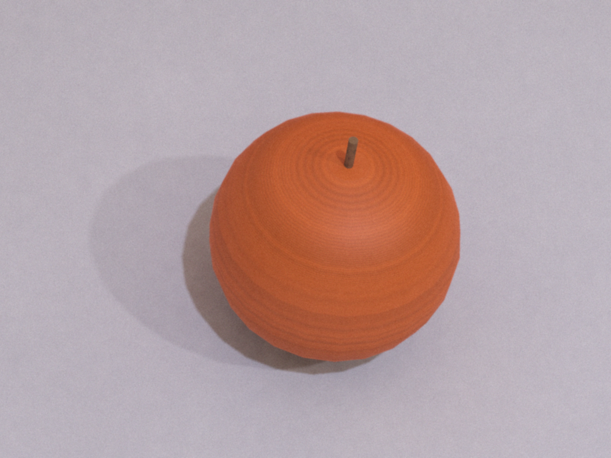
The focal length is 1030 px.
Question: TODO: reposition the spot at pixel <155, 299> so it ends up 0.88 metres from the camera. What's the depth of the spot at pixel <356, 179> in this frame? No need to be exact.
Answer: About 0.27 metres.

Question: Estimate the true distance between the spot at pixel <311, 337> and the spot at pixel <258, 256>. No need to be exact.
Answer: About 0.03 metres.

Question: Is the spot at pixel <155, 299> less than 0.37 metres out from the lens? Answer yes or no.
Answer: Yes.

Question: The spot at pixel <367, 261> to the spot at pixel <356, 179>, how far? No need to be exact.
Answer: About 0.02 metres.

